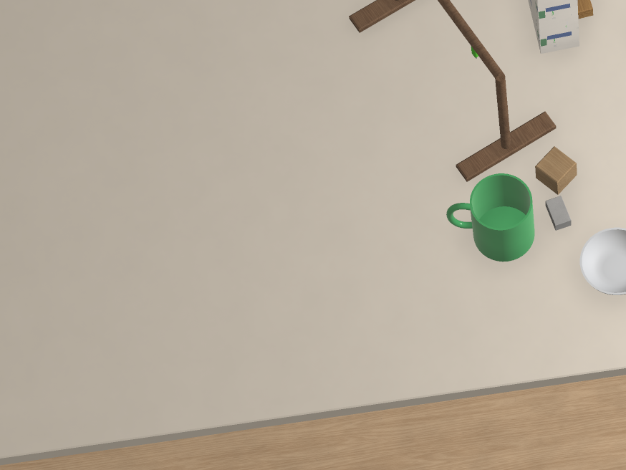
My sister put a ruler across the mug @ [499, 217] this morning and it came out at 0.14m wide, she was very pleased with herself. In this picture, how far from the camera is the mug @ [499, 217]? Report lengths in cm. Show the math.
Physical span ≈ 14.0 cm (as stated)
Opposite edges: (473, 189), (531, 246)
Span in the image = sqrt((531 - 473)^2 + (246 - 189)^2) = 81 px
Focal length ≈ 3230 px
Distance from the camera = focal length * physical span / span in the image = 3230 * 14.0 / 81 = 558.3 cm
